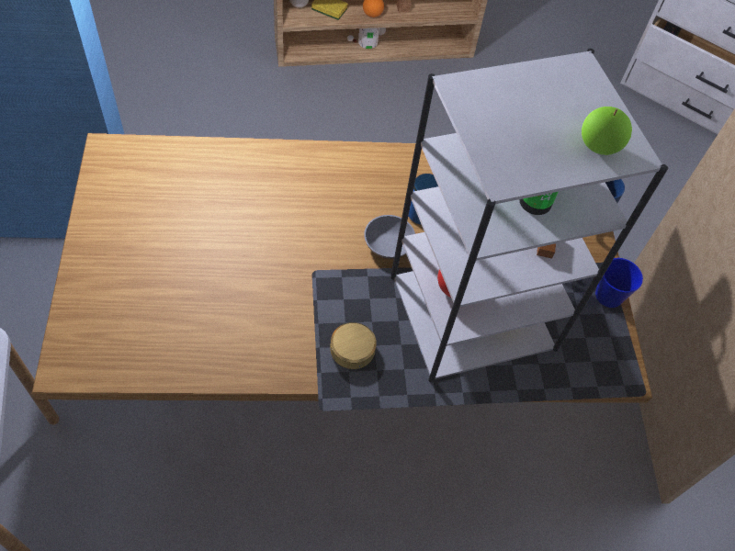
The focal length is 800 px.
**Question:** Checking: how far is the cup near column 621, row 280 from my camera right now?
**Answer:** Approximately 1.61 m.

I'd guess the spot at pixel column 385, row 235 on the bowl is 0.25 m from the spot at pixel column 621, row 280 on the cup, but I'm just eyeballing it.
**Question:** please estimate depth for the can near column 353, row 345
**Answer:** Close to 1.47 m.

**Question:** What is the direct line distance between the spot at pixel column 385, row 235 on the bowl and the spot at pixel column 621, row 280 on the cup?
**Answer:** Around 0.49 m.

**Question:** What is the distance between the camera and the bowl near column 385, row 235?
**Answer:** About 1.65 m from the camera.

